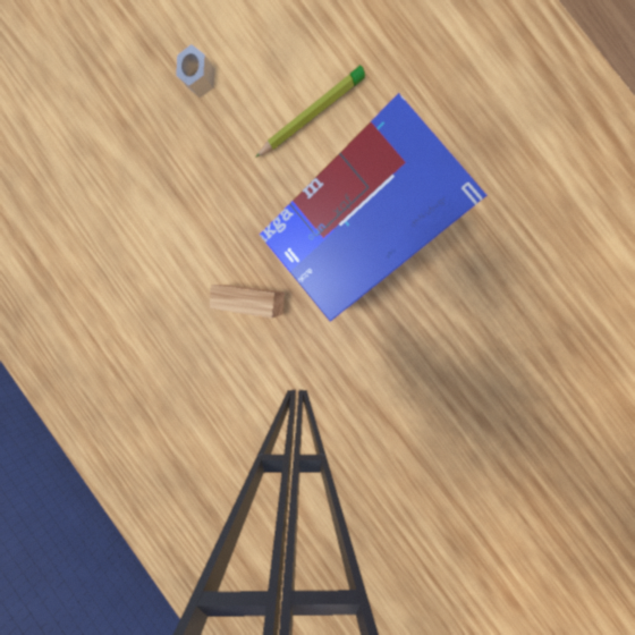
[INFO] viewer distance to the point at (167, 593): 30.2 centimeters
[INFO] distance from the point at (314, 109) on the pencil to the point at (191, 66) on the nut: 11.9 centimeters
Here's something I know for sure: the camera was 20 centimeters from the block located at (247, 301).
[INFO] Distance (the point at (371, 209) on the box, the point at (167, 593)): 49.1 centimeters
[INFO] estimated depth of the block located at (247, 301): 20 centimeters
